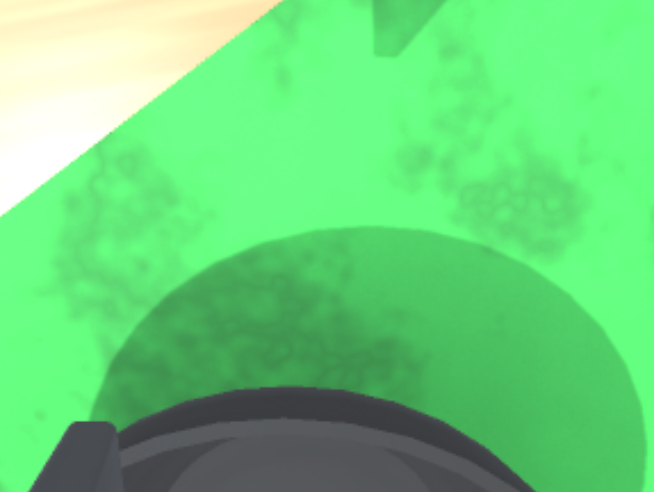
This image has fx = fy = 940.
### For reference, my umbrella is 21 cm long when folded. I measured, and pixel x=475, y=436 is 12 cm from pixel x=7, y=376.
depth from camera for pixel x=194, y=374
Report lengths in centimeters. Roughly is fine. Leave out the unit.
24

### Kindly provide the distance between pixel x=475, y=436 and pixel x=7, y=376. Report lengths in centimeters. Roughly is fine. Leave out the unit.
12

